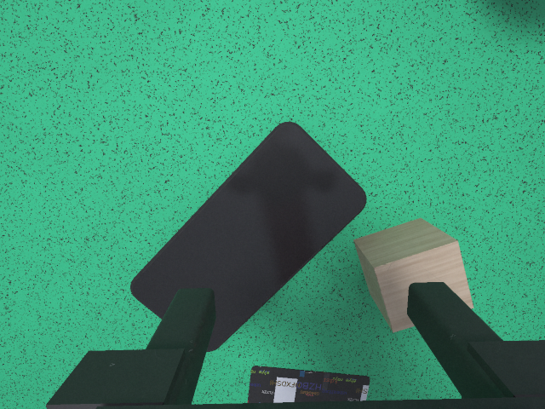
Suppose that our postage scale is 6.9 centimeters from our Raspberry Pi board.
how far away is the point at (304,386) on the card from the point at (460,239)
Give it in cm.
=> About 14.9 centimeters, straight-line.
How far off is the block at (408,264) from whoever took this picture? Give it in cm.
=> That's 18.3 centimeters.
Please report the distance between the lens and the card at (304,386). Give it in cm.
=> It's about 25.2 centimeters away.
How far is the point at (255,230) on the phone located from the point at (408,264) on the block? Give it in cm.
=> Roughly 9 centimeters.
